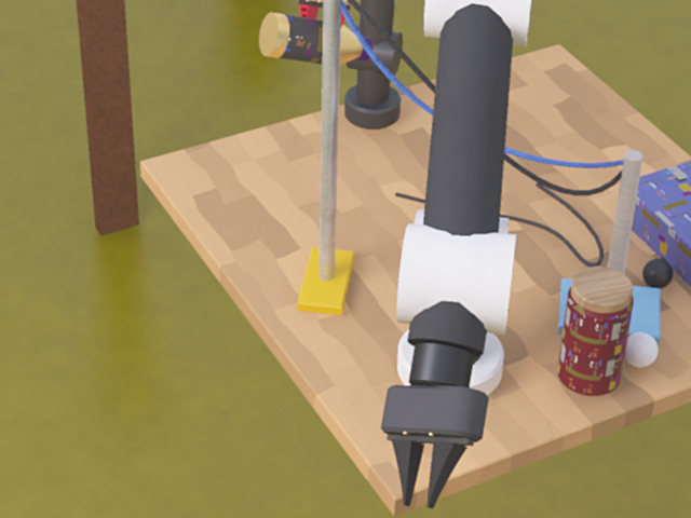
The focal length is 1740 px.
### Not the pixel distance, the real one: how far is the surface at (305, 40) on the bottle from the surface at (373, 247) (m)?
0.33 m.

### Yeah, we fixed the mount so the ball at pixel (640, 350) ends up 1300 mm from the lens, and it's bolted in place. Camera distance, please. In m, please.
1.3 m.

